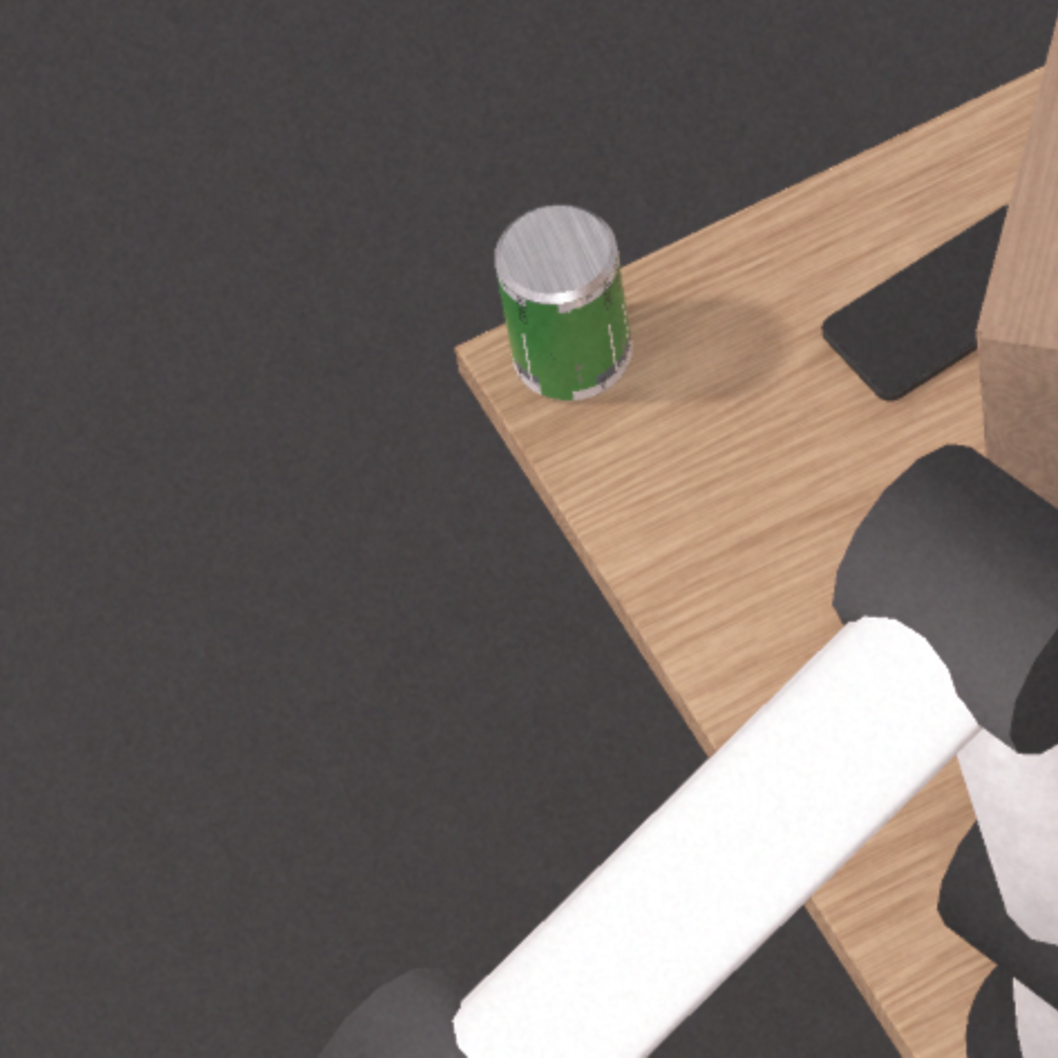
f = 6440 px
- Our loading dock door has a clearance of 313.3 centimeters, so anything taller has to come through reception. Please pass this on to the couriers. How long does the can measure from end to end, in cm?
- roughly 12 cm
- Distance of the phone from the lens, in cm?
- roughly 396 cm
